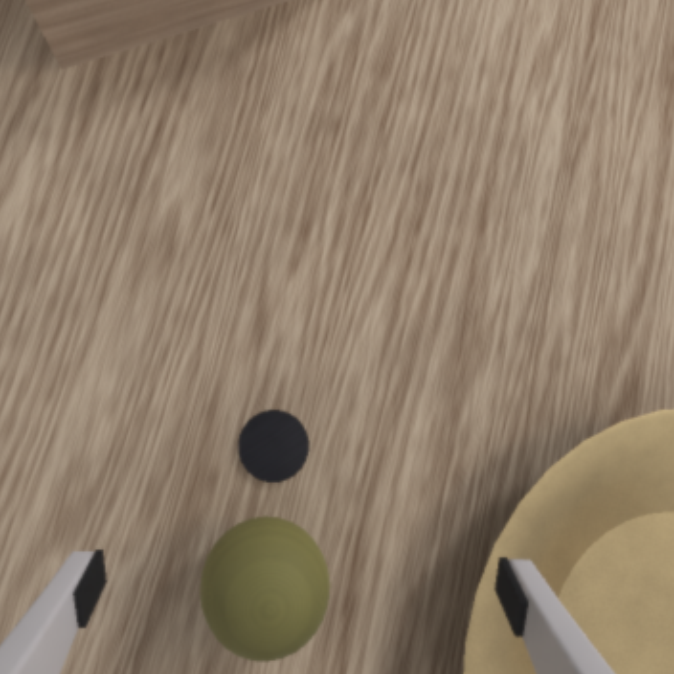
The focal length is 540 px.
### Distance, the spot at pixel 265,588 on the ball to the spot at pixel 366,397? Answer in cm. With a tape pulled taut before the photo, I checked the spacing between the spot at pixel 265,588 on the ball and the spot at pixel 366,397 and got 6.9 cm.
6.9 cm

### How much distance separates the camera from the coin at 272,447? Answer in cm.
17.3 cm

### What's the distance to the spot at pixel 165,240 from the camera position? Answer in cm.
17.4 cm

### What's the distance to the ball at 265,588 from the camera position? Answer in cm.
13.6 cm

